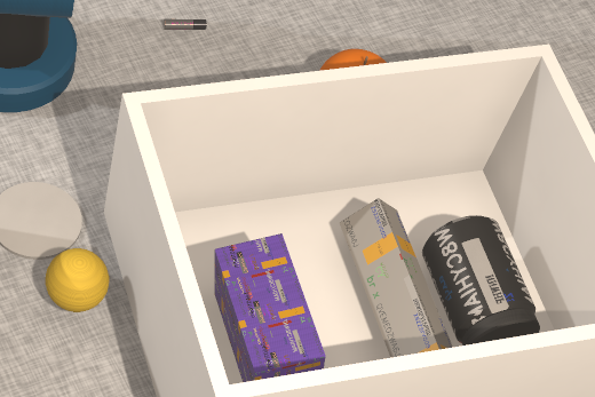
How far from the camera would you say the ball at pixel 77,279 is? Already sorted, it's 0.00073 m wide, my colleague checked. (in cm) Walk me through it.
0.00073 m can't be right, so I'll go by the picture.
Actual size ≈ 5.4 cm
Edge pixels: (46, 280), (108, 280)
Apparent size = 108 - 46 = 62 px
Focal length ≈ 1420 px
Distance = focal length · actual size / apparent size = 1420 · 5.4 / 62 = 123.7 cm
